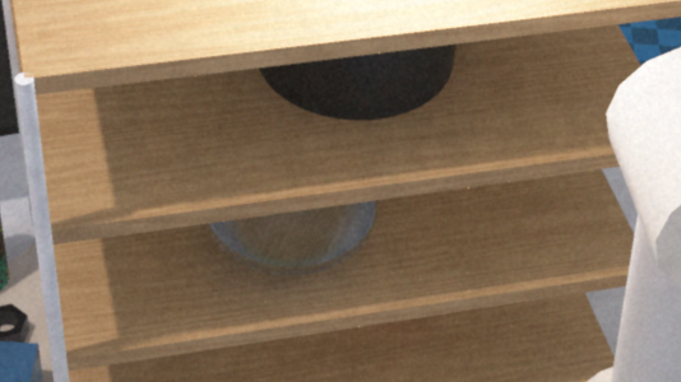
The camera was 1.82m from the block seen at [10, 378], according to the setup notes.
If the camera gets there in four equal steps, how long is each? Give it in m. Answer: 0.455
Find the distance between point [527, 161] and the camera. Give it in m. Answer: 1.62
